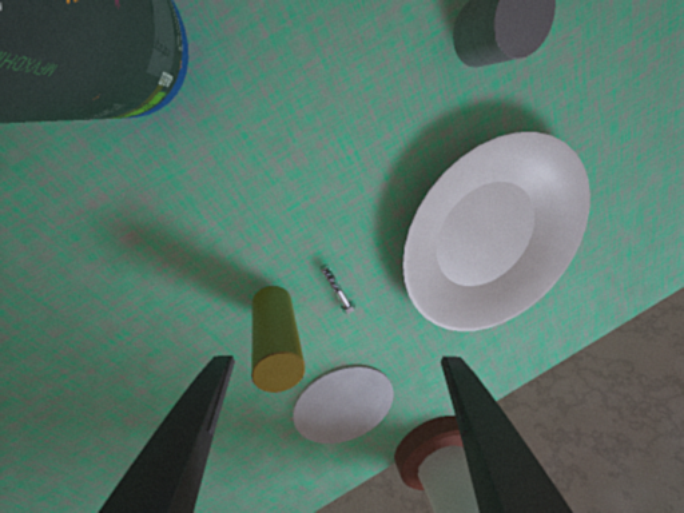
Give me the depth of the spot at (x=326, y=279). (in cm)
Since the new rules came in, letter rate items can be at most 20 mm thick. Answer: 21.5cm
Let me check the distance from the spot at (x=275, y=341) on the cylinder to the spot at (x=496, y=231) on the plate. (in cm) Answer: 17.8cm
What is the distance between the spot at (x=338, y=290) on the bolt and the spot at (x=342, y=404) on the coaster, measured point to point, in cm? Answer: 11.7cm
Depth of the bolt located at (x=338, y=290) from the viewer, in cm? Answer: 21.2cm
